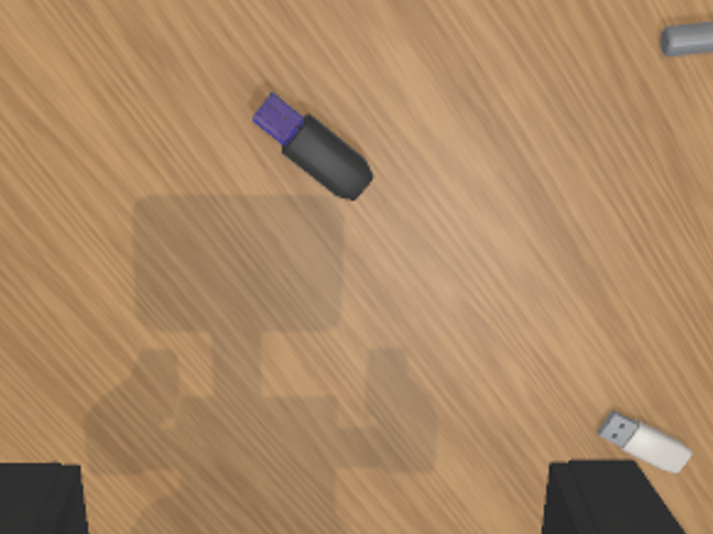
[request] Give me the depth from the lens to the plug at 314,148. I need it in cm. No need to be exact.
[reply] 36
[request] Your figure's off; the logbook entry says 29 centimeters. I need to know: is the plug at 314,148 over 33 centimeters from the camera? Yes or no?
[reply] no
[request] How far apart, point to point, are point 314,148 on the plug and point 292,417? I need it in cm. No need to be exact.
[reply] 10
